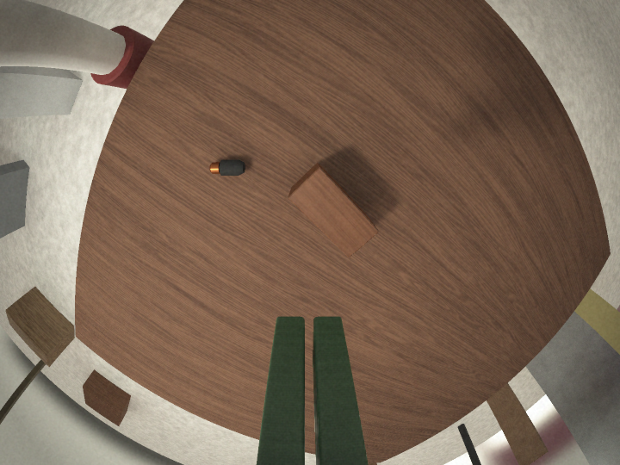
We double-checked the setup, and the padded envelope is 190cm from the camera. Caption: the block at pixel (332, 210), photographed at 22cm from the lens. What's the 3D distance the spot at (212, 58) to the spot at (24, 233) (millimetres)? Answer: Straight line: 2059 millimetres.
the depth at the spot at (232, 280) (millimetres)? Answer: 308 millimetres.
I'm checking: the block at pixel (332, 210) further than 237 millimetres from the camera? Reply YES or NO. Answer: NO.
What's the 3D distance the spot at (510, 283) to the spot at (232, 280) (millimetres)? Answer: It comes to 428 millimetres.
